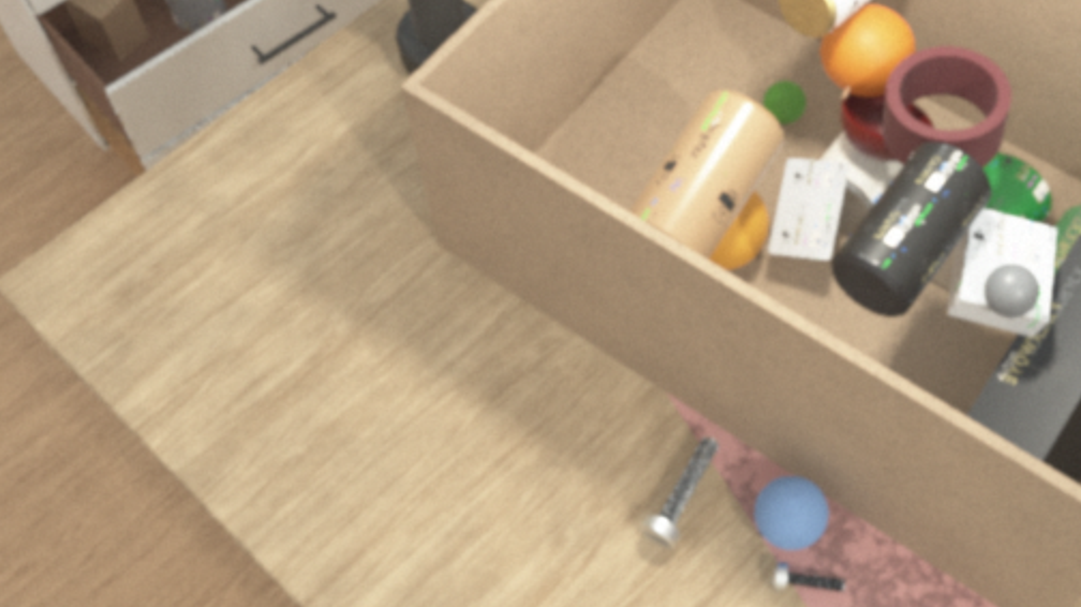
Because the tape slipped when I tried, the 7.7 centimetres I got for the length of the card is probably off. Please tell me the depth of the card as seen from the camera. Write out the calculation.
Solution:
Real size ≈ 8.4 cm
Edge pixels: (799, 256), (818, 162)
Apparent size = √((818 - 799)² + (256 - 162)²) = 96 px
Focal length ≈ 1410 px
Depth = focal length · real size / apparent size = 1410 · 8.4 / 96 = 123.4 cm
